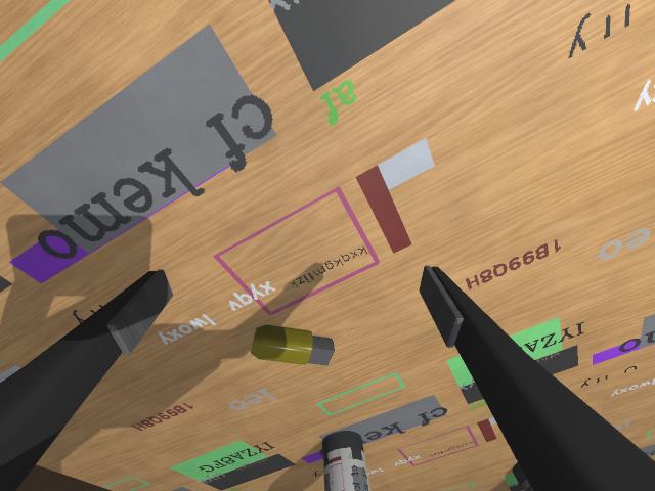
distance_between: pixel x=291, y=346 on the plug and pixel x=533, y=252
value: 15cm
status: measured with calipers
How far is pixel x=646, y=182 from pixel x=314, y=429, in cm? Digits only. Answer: 27.8
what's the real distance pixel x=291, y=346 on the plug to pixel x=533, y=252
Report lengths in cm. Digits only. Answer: 15
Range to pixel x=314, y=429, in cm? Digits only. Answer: 23
